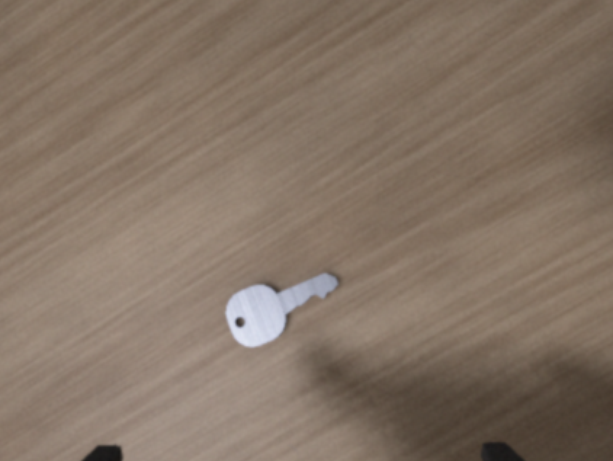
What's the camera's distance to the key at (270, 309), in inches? Close to 7.8 inches.
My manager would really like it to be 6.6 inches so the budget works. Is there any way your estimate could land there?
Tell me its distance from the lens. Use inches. It's 7.8 inches away.
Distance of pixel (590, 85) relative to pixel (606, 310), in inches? 3.2 inches or so.
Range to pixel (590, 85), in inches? 7.6 inches from the camera.
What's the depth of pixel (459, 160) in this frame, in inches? 7.8 inches from the camera.
